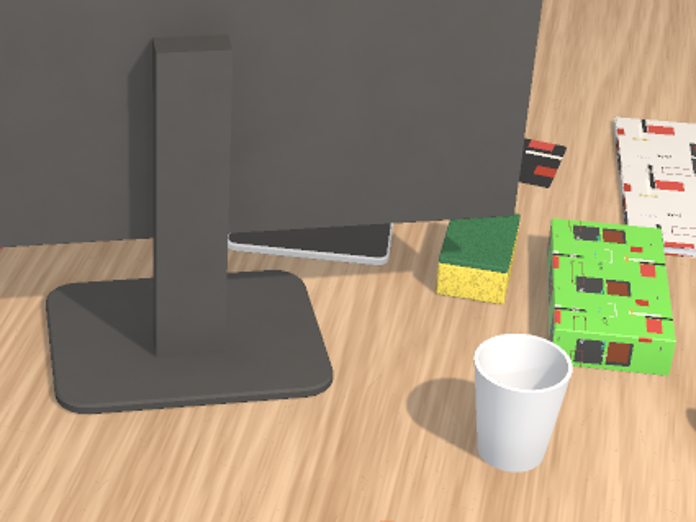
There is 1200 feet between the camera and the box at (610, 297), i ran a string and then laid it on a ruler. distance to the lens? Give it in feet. 1200 feet can't be right. It looks like about 4.7 feet.
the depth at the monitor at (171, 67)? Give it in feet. 4 feet.
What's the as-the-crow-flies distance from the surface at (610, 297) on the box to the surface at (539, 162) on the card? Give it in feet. 0.9 feet.
